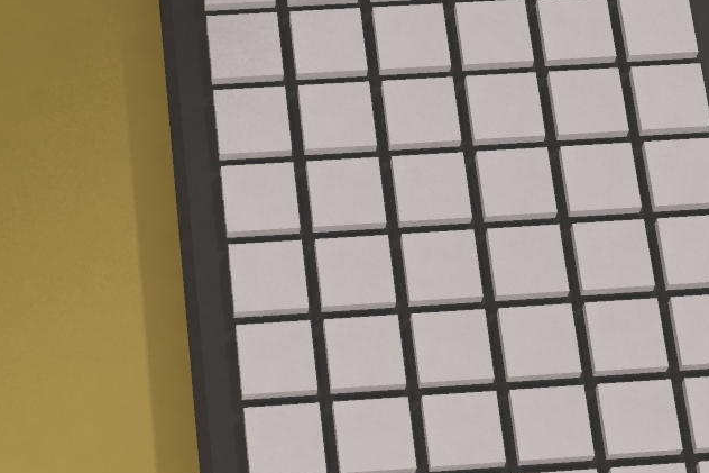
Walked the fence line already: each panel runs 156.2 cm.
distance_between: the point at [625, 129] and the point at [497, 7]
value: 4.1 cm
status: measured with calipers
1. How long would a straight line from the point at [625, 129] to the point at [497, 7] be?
4.1 cm
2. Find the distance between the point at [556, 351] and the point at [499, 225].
3.3 cm
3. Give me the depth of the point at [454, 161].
61.7 cm
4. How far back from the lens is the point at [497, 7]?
63.4 cm
